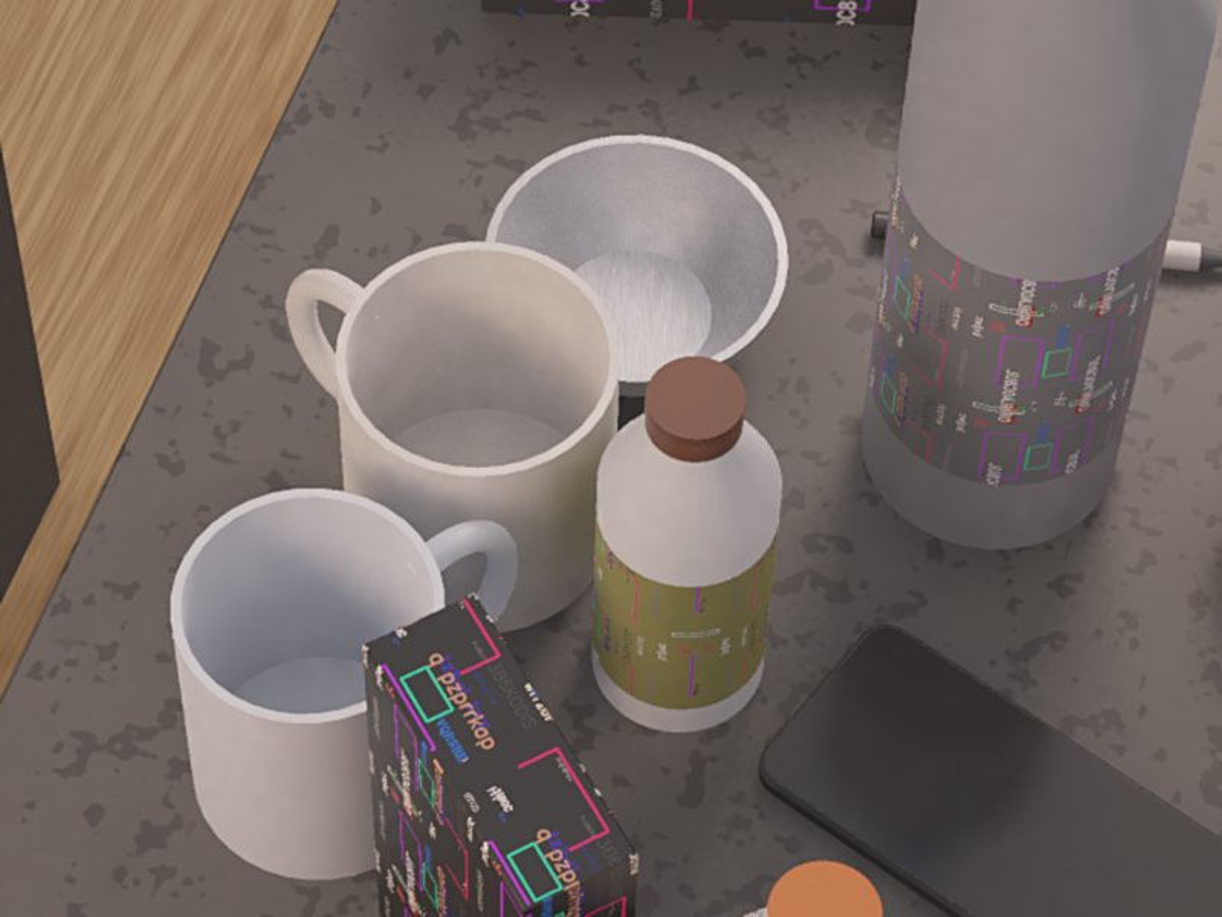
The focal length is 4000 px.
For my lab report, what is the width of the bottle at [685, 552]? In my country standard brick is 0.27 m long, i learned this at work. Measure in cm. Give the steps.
Depth ≈ 123.8 cm
Opposite edges: (596, 539), (774, 548)
Size in the image = sqrt((774 - 596)^2 + (548 - 539)^2) = 178 px
Real size = depth * size in the image / focal length = 123.8 * 178 / 4000 = 5.5 cm
